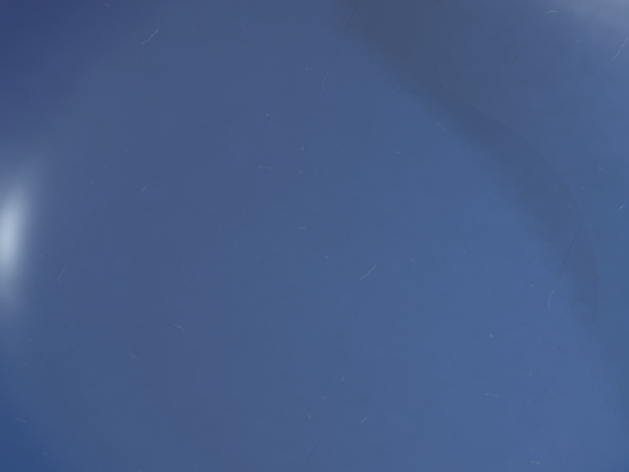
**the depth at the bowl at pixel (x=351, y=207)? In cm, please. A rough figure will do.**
Approx. 38 cm.

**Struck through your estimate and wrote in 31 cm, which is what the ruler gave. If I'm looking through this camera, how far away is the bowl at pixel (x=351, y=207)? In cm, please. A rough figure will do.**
31 cm.

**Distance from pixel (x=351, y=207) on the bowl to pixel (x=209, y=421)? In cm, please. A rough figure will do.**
Approx. 4 cm.

